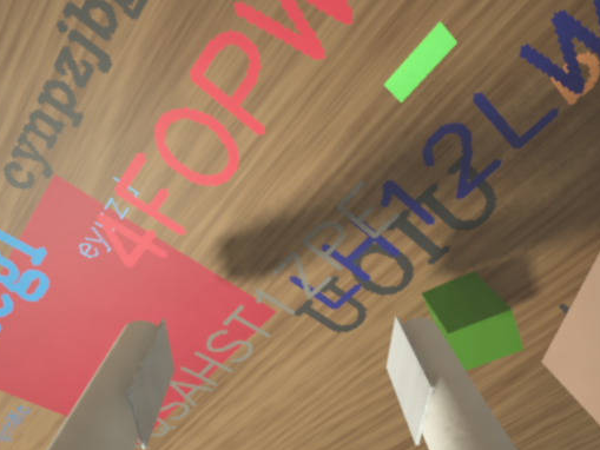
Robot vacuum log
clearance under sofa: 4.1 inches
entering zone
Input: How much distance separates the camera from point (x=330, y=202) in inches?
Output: Approximately 4.9 inches
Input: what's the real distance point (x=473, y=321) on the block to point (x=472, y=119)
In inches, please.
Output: Approximately 3 inches
